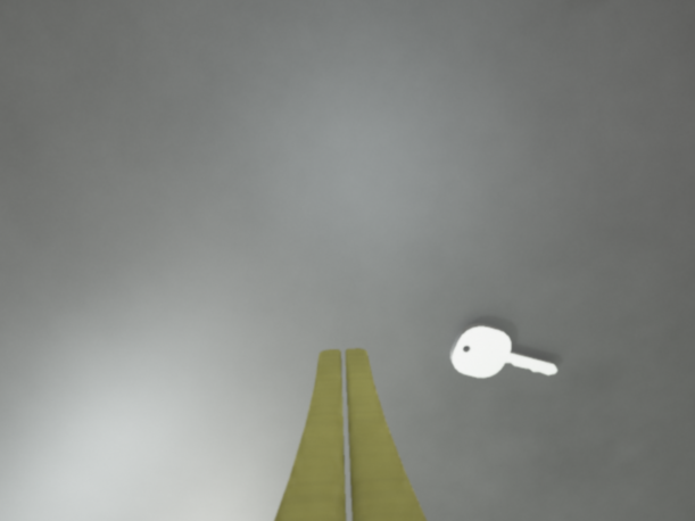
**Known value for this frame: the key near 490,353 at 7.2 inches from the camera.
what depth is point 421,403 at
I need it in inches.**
7.7 inches

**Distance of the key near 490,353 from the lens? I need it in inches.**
7.2 inches

